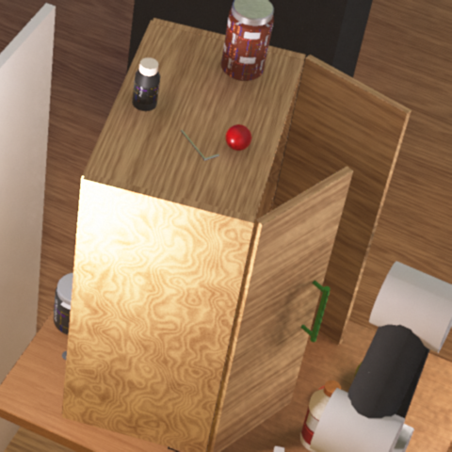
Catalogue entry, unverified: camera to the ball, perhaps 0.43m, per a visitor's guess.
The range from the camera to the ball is 2.34m.
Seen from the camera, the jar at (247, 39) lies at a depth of 2.42m.
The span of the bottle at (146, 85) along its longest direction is 0.09m.
